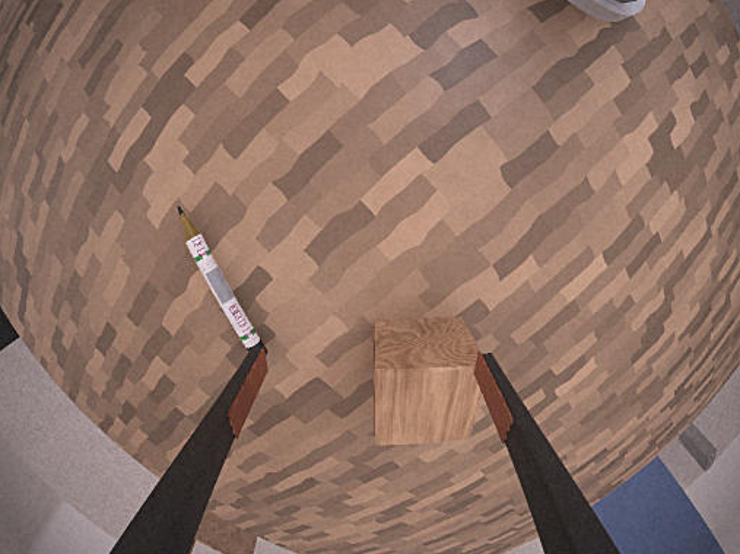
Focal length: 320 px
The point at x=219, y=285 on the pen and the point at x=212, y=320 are 3.4 cm apart.
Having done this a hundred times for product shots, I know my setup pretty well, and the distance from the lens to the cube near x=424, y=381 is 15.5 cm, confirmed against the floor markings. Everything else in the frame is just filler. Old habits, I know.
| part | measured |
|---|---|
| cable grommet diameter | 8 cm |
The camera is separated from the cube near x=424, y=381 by 15.5 cm.
